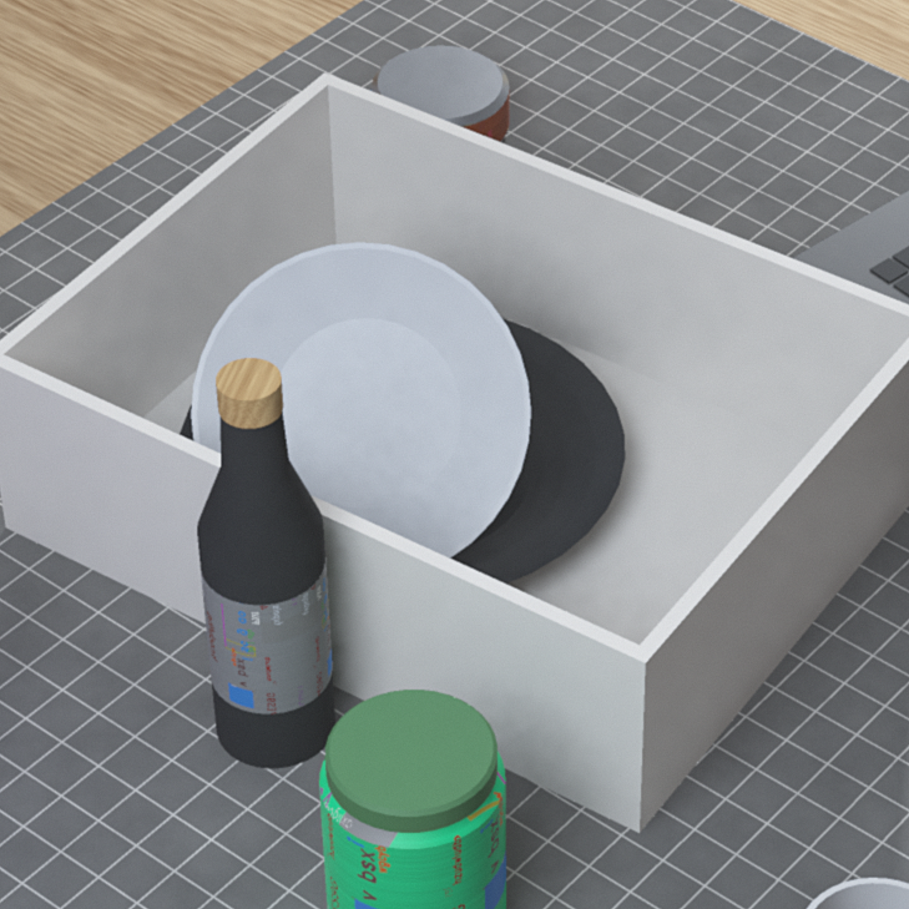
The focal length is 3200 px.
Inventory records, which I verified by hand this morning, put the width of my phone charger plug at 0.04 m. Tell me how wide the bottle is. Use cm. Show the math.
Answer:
Depth ≈ 151.8 cm
Edges: (200, 567), (325, 558)
Apparent size = √((325 − 200)² + (567 − 558)²) = 125 px
True size = depth × apparent size ÷ focal length = 151.8 × 125 ÷ 3200 = 5.9 cm
